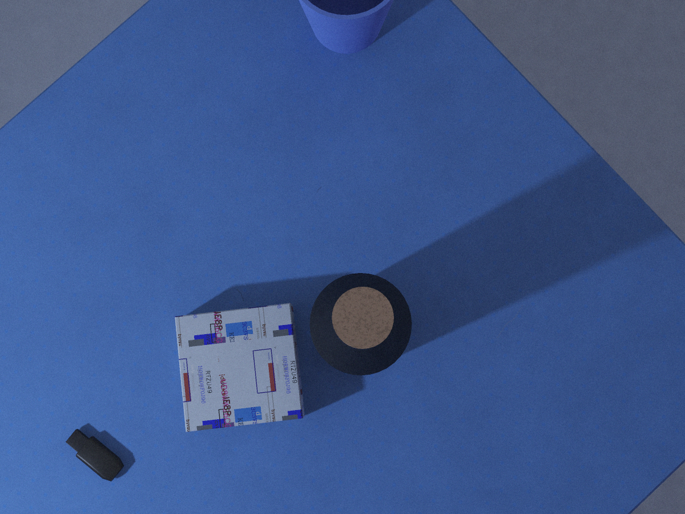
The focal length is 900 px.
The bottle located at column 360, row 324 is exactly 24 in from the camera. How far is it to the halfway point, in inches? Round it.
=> 12 in.
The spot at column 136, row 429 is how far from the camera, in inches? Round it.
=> 36 in.
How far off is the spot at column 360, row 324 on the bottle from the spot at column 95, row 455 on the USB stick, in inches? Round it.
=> 17 in.
